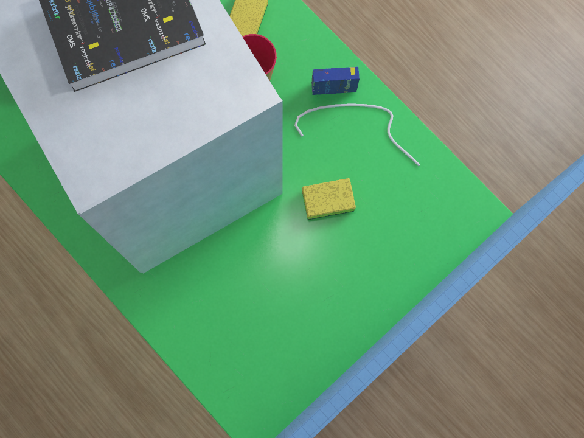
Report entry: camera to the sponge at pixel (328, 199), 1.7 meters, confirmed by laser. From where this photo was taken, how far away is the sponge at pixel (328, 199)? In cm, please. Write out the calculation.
Distance from the camera ≈ 170.0 cm, as given
No estimate is needed, so the answer is 170.0 cm.
